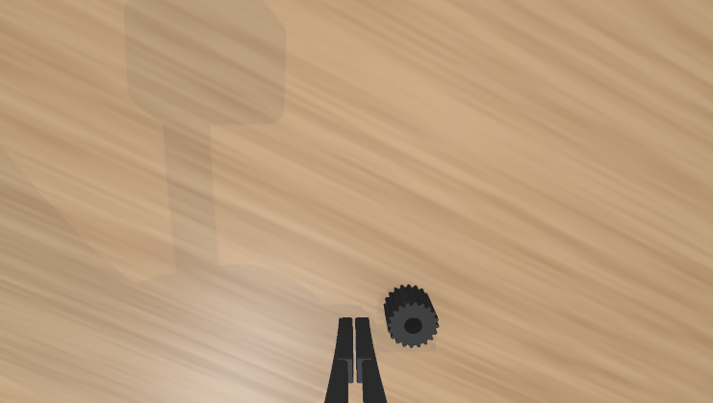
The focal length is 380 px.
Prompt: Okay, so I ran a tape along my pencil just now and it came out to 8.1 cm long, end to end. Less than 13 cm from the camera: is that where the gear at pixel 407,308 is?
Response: Nope

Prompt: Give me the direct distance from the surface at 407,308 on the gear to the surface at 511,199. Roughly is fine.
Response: Roughly 7 cm

